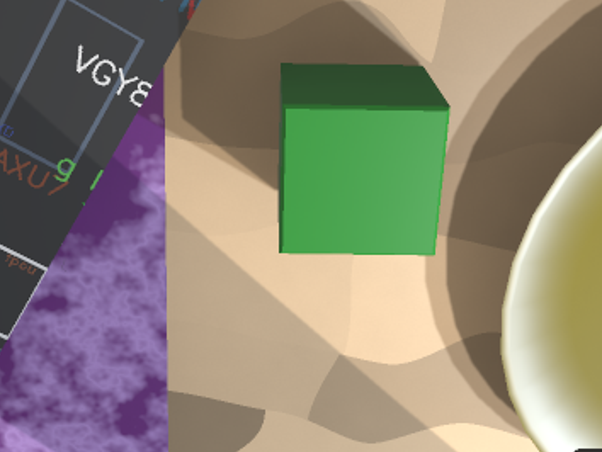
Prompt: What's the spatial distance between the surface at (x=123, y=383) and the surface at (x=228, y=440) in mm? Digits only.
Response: 45

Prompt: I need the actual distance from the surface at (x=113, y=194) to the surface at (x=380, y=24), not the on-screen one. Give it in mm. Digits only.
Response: 99

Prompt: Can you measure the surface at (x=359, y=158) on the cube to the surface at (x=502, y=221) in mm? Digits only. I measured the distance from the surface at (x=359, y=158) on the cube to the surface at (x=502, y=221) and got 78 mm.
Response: 78

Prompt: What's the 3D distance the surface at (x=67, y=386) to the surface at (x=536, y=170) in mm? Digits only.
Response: 177

